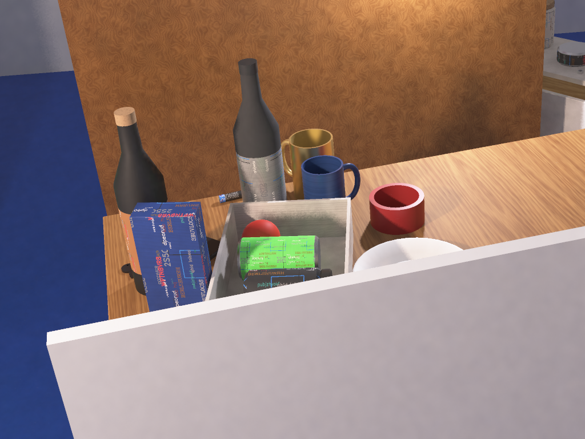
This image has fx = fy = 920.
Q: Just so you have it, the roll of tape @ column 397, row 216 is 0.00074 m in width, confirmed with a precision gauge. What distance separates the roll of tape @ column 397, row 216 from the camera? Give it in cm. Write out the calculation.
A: 0.00074 m can't be right, so I'll go by the picture.
Actual span ≈ 9.0 cm
Edges: (370, 209), (424, 208)
Apparent span = √((424 − 370)² + (209 − 208)²) = 54 px
Distance from the camera = focal length × actual span / apparent span = 920 × 9.0 / 54 = 153.3 cm
